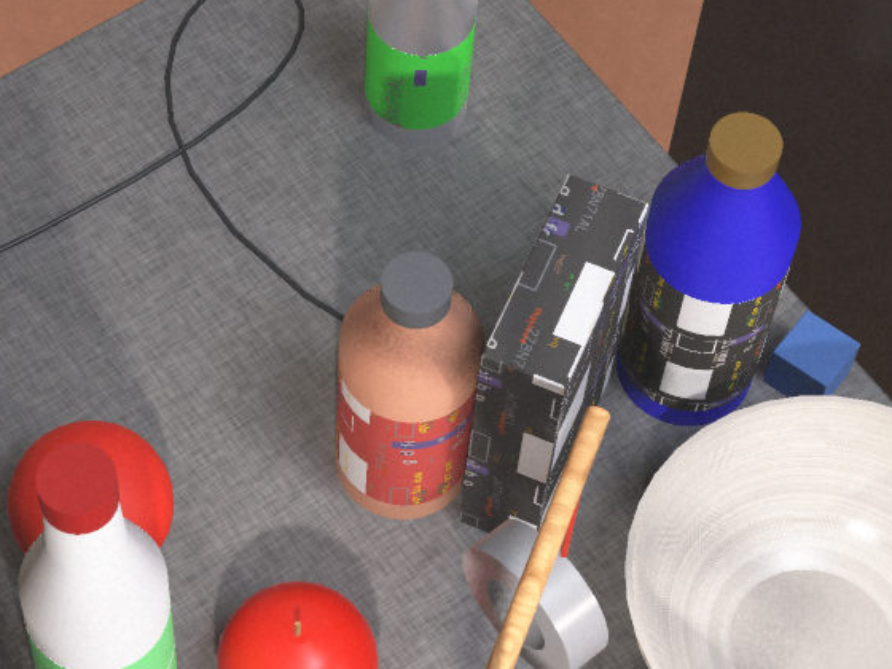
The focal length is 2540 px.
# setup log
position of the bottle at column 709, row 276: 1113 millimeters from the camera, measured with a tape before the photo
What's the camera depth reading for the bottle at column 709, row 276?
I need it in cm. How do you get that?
Depth ≈ 111.3 cm, as given
No estimate is needed, so the answer is 111.3 cm.
